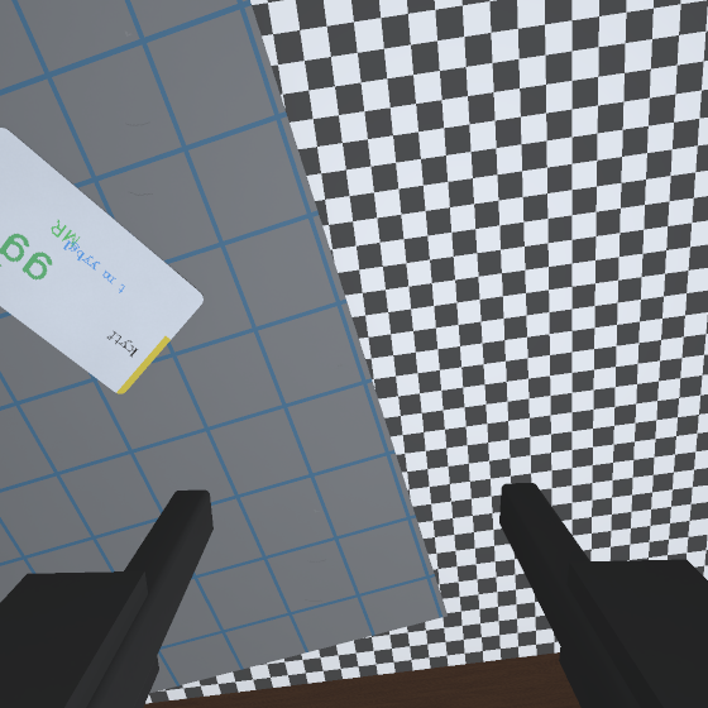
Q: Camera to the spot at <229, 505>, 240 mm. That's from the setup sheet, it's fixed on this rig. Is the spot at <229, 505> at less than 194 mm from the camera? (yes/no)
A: no
